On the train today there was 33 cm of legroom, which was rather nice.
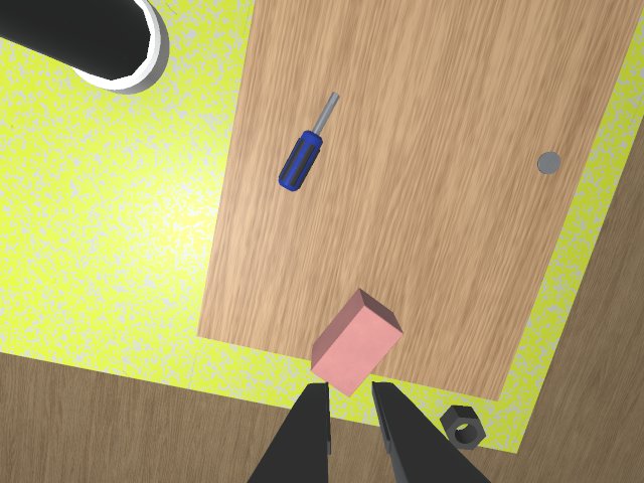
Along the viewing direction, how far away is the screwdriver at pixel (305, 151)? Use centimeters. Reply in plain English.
Roughly 30.8 cm.
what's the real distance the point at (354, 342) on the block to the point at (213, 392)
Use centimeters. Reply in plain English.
Around 18.4 cm.
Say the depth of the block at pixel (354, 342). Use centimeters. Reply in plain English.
It's 31.1 cm away.
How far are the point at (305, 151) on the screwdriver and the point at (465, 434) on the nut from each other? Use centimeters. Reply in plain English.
It's about 35.2 cm.
